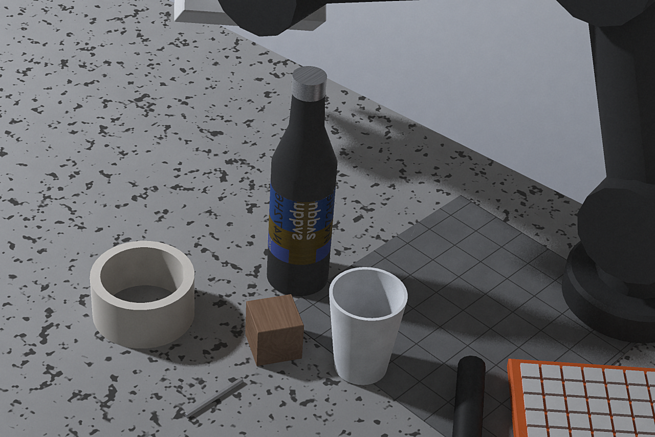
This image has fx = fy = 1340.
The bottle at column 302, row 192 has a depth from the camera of 119.7 centimeters.
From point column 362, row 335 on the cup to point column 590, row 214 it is 24.1 centimeters.
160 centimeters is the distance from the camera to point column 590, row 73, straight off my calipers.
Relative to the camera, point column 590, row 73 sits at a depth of 160 centimeters.
